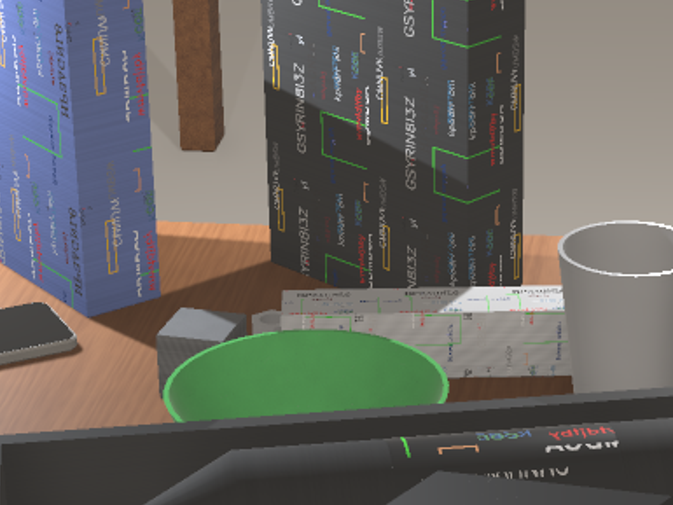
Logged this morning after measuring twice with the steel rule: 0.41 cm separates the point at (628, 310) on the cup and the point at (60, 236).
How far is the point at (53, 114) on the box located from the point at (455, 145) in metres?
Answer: Just about 0.26 m.
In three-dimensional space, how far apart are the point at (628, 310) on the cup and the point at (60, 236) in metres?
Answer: I think there's been a mix-up: it looks like 0.41 m, not 0.41 cm.
